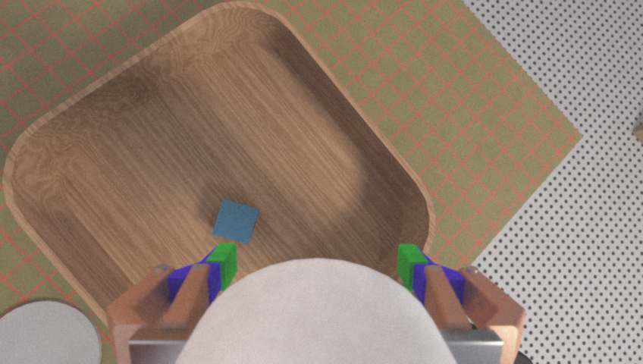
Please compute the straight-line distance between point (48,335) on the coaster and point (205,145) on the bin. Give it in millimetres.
The distance is about 227 mm.

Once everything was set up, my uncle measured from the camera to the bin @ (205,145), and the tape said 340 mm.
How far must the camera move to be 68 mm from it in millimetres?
That would be 272 mm.

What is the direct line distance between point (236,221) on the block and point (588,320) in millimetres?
I get 1785 mm.

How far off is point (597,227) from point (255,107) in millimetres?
Straight line: 1780 mm.

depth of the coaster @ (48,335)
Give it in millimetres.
That's 301 mm.

